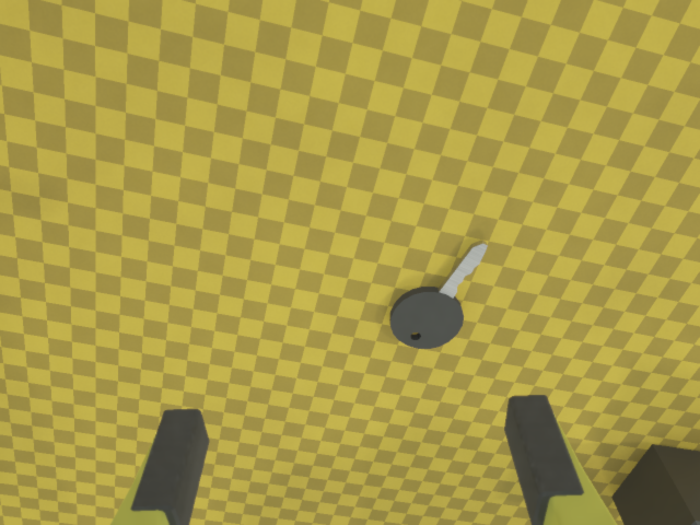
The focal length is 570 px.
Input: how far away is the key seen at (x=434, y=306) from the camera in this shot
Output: 208 mm.
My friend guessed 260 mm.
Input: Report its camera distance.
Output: 208 mm.
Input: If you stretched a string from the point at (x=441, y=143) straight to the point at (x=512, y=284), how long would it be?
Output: 62 mm.
